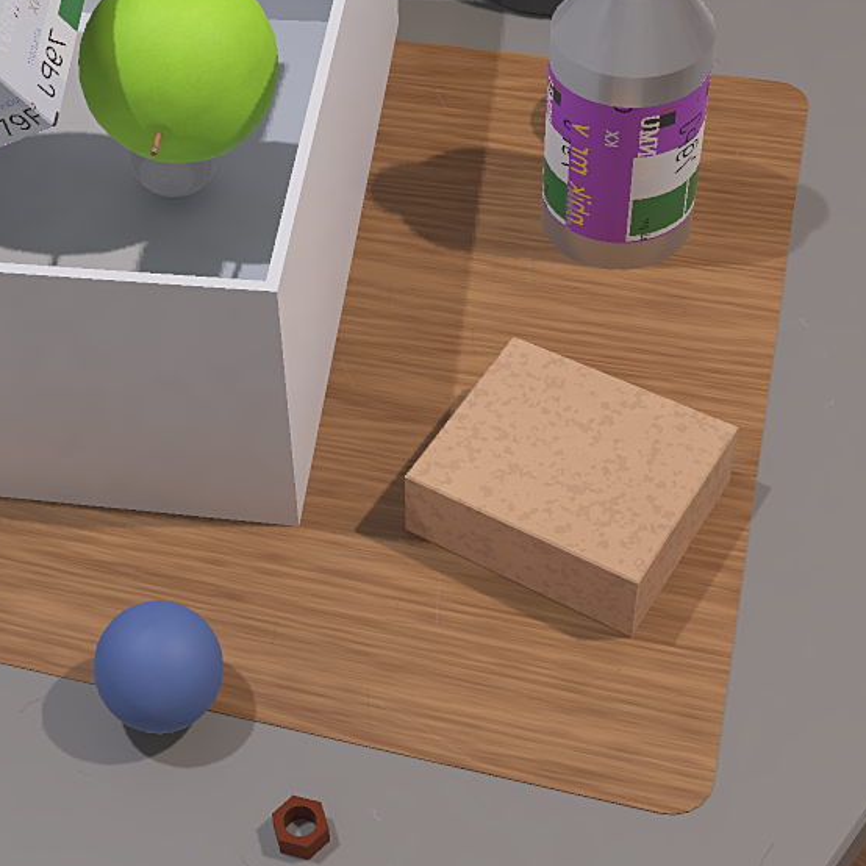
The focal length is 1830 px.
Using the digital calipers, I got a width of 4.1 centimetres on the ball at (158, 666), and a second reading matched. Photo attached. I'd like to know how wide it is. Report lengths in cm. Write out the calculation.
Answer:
Physical size ≈ 4.1 cm (your figure)
Answer: 4.1 cm
